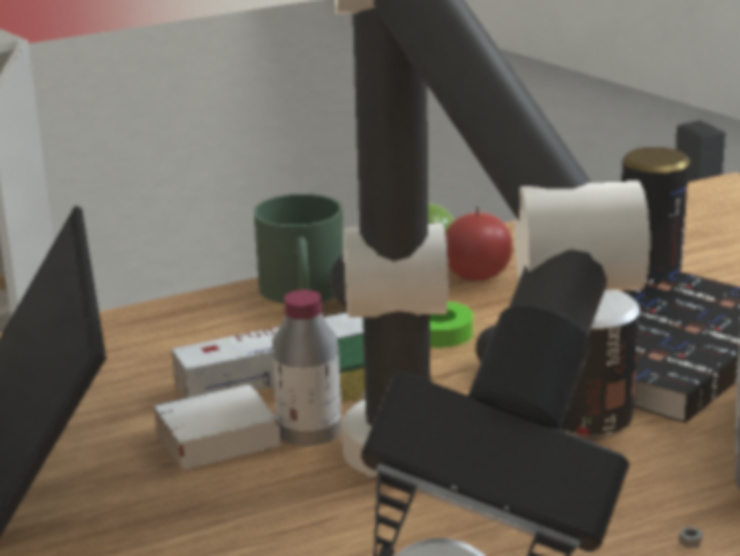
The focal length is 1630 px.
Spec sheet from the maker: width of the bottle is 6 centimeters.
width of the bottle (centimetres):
6
